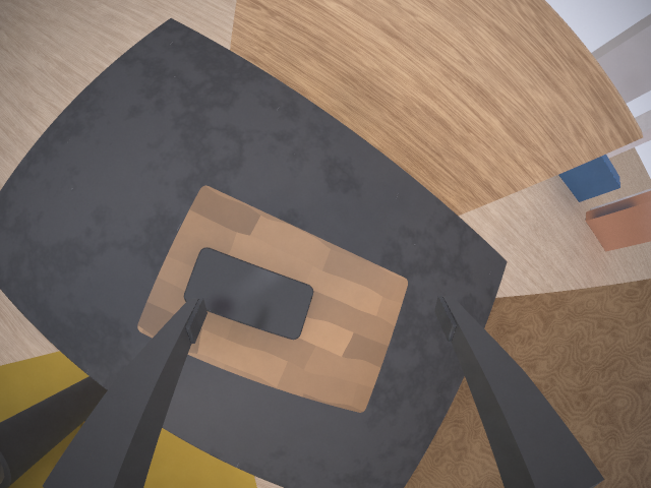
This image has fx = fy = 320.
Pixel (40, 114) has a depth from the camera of 91.1 centimeters.
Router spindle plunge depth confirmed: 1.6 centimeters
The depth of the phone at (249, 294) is 38.3 centimeters.
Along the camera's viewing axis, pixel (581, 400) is 35.4 centimeters out.
